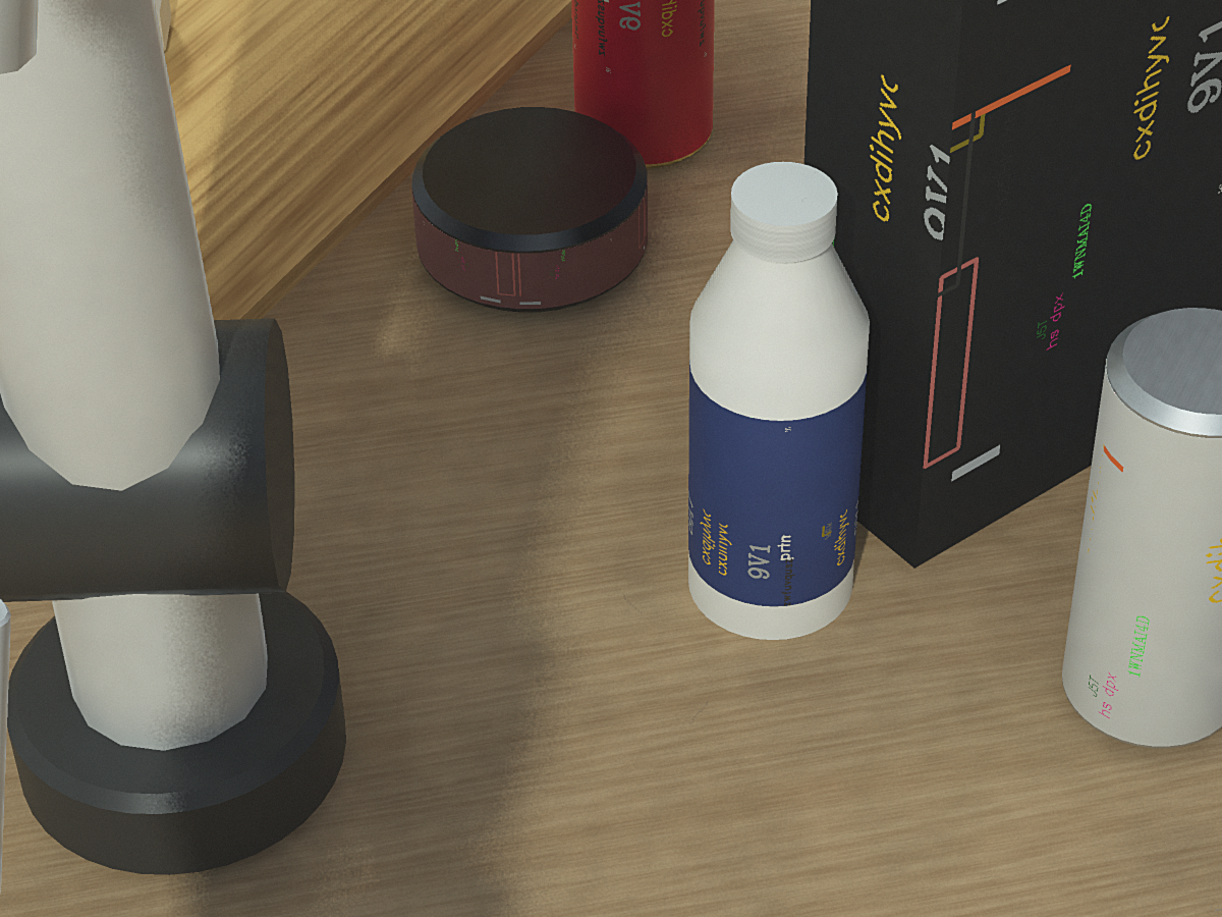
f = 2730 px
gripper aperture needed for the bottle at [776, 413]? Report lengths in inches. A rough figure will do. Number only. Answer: 2
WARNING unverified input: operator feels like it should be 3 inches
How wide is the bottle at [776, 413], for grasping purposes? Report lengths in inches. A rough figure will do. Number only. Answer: 2
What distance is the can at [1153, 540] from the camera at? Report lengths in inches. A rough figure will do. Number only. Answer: 30
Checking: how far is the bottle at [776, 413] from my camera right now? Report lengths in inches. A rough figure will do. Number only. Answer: 31
